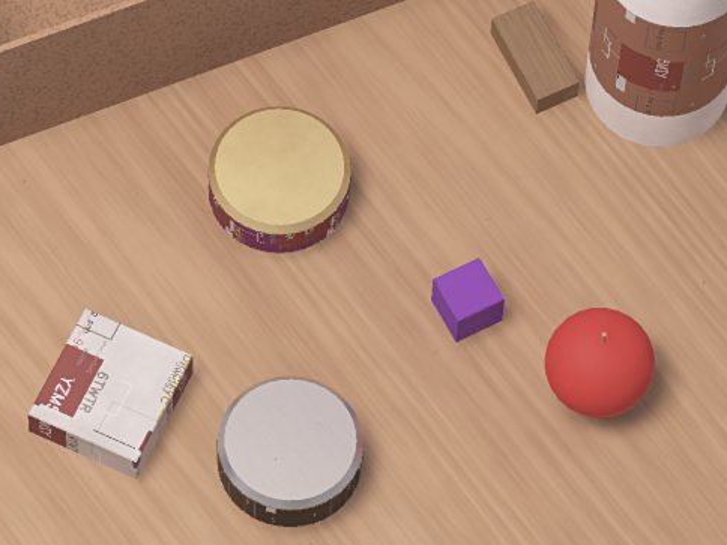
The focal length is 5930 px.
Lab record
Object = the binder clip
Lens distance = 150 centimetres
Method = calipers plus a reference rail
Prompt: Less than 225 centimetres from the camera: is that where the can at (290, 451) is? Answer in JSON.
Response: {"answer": false}

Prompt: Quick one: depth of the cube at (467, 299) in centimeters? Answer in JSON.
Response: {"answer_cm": 350}

